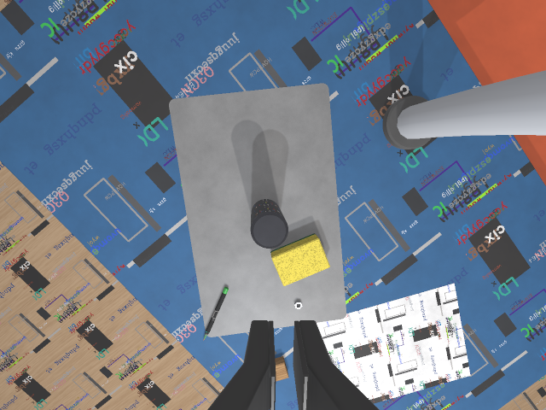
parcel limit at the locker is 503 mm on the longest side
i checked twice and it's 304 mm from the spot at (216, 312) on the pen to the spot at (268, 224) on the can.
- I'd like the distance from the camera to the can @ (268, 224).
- around 528 mm
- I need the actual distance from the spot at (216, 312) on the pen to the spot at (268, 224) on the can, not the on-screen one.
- 304 mm
